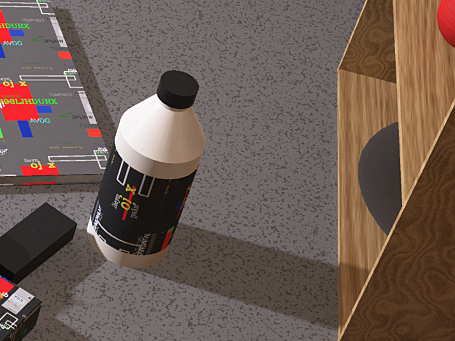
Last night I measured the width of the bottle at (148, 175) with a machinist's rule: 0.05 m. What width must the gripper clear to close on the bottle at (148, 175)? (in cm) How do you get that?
True size = 5.0 cm (from the question)
No estimate is needed, so the answer is 5.0 cm.
